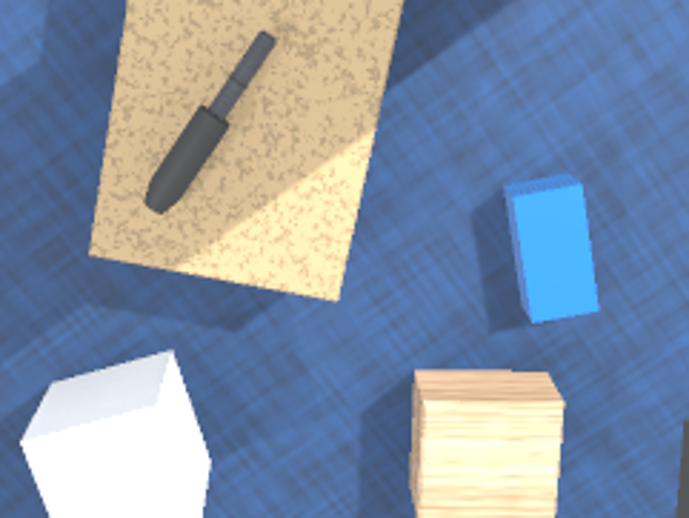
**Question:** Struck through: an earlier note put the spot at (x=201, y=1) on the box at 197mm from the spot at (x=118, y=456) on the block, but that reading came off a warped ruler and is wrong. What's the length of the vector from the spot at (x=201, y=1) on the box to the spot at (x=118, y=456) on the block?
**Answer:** Approx. 156mm

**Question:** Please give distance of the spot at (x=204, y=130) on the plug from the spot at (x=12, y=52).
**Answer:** Approx. 95mm

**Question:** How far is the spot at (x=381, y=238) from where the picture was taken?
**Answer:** Approx. 390mm

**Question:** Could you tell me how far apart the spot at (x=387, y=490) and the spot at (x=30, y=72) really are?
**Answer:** Approx. 211mm

